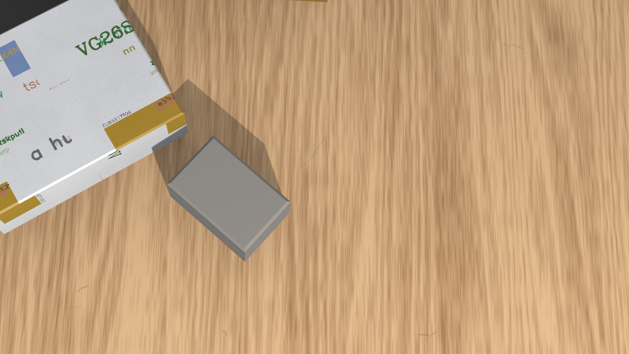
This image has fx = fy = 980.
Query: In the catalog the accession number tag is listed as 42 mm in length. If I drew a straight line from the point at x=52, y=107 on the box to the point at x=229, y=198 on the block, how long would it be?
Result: Roughly 81 mm
